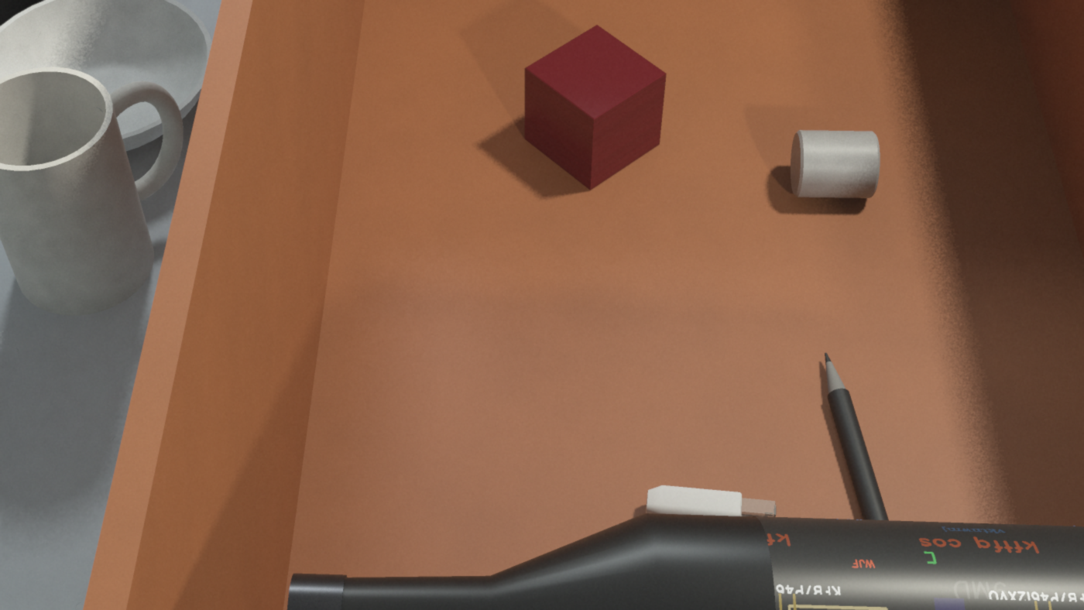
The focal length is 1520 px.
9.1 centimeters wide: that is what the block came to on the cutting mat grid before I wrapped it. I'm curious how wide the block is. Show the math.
Physical span ~ 9.1 cm (as stated)
No estimate is needed, so the answer is 9.1 cm.
